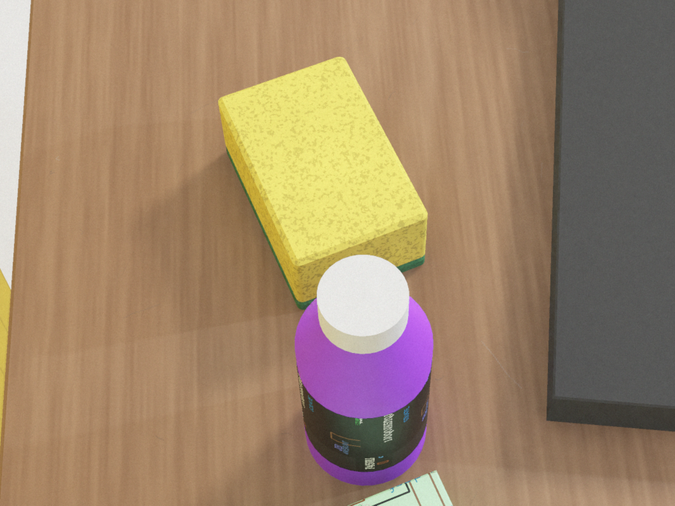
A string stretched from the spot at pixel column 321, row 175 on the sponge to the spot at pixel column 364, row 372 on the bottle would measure 12.4 centimetres.
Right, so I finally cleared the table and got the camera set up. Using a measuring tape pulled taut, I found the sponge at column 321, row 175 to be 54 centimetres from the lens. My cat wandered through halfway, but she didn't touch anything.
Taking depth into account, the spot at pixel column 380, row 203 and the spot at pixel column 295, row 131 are 5 centimetres apart.
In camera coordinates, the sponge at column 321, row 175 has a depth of 54 centimetres.
